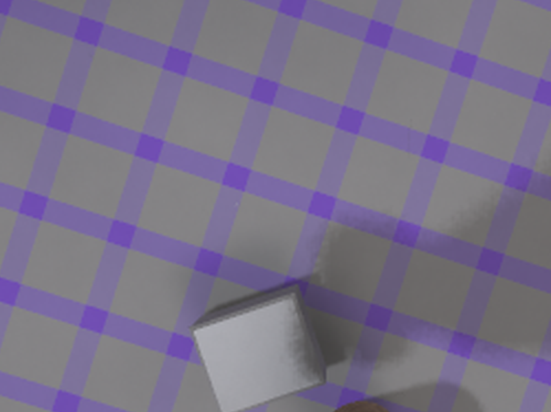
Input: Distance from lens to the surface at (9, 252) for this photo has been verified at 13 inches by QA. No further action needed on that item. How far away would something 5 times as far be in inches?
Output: 65 inches
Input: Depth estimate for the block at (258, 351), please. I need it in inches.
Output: approx. 11.6 inches
